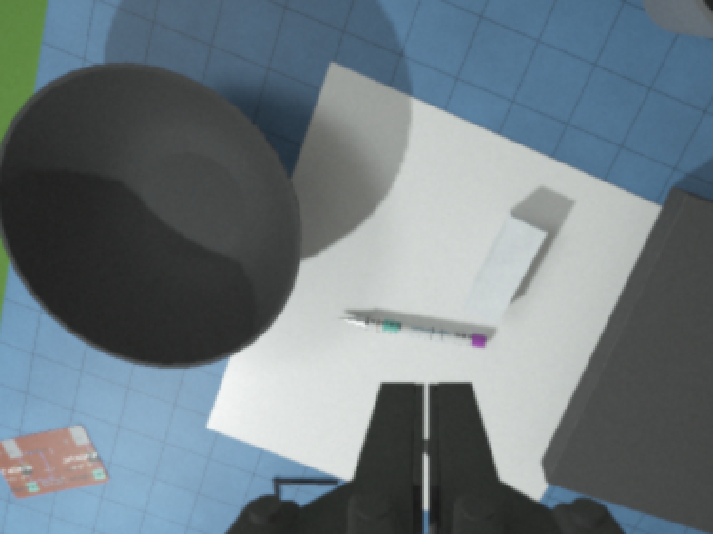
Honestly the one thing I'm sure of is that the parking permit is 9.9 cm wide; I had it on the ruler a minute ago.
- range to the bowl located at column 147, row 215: 39.8 cm
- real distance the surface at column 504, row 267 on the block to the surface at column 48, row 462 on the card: 39.3 cm
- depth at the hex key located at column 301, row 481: 44.8 cm
